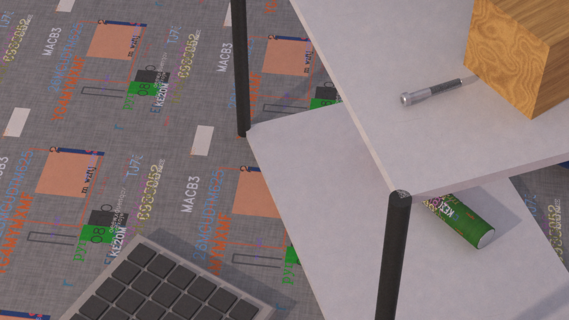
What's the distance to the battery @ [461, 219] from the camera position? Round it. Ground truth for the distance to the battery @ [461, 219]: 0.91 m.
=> 0.91 m
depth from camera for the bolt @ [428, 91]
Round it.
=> 0.65 m
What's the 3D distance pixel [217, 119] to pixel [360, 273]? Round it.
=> 0.23 m
